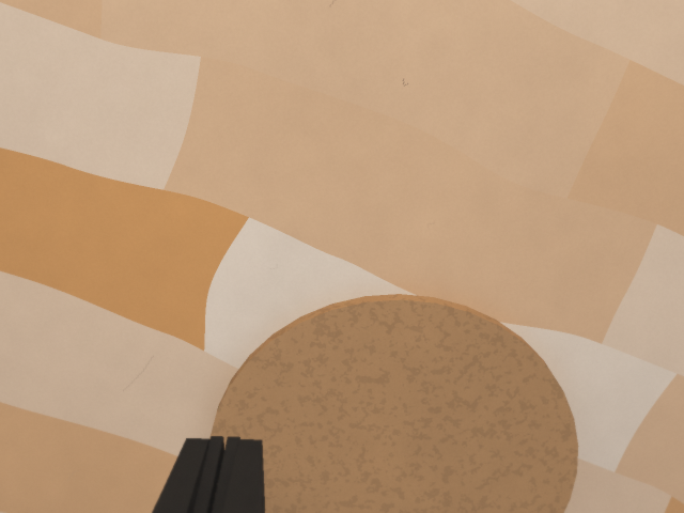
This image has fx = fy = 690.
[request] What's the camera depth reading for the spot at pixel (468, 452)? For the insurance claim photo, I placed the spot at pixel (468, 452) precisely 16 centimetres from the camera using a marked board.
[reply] The depth is 16 centimetres.
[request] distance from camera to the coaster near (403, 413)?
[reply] Depth: 15.6 centimetres.
